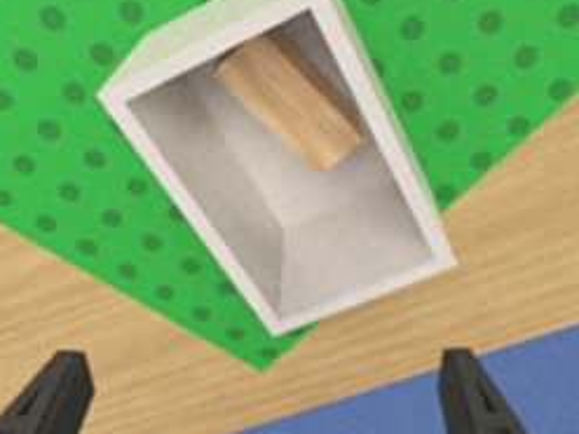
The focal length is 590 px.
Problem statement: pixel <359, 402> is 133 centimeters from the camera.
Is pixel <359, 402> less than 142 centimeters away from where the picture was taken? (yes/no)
yes
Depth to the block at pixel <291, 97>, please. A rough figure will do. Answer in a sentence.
The z-distance from the camera to the block at pixel <291, 97> is 25 centimeters.
